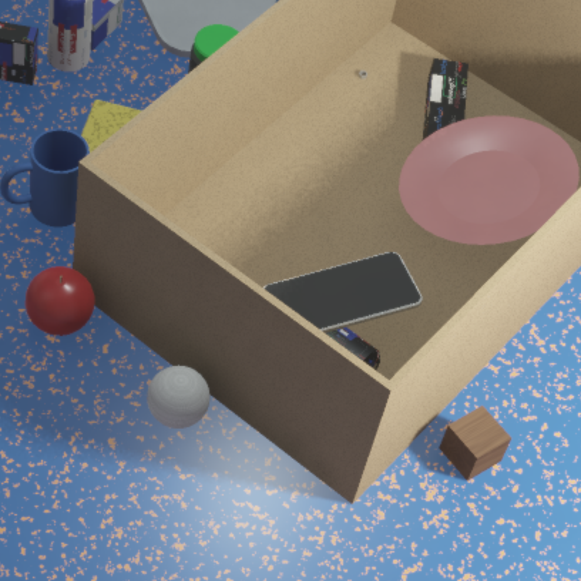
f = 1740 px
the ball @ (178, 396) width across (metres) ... 0.06
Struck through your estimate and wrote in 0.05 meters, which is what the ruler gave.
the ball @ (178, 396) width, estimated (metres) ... 0.05
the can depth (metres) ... 1.63
